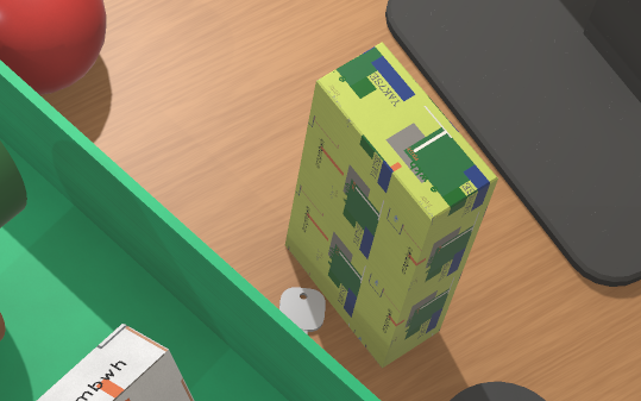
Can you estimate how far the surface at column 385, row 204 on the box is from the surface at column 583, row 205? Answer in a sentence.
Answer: That's roughly 0.197 meters.
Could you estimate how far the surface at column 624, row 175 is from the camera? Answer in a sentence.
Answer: It's 1.064 meters away.
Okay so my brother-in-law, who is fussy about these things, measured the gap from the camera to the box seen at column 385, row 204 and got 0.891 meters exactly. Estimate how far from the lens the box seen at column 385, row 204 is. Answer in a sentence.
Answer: It's 0.891 meters away.
